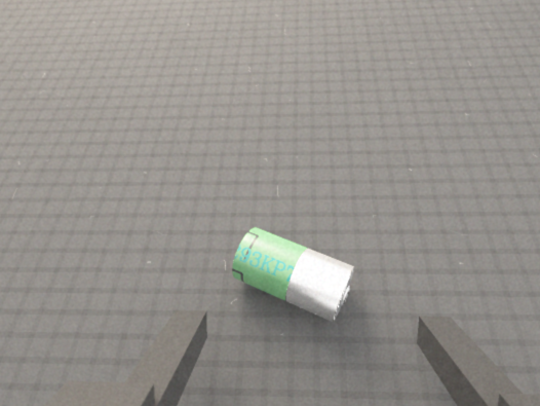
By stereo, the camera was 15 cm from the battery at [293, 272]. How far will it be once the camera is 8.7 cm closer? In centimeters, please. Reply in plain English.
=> That comes to 6.3 cm.
